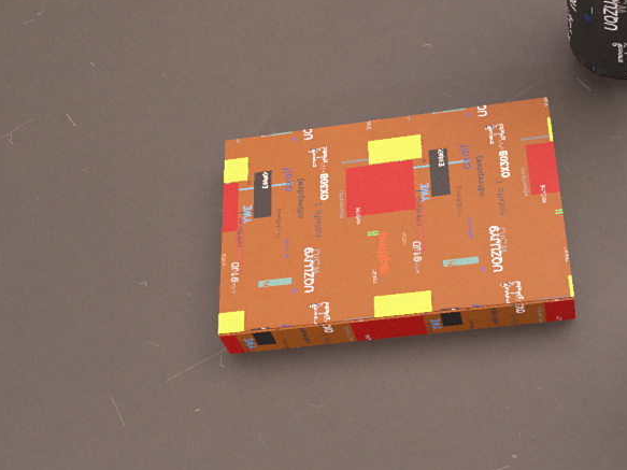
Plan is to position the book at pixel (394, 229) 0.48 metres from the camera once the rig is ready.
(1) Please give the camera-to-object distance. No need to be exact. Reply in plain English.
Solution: Looks like 0.62 metres.
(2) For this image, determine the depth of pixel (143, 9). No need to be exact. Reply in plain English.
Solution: Looks like 0.78 metres.
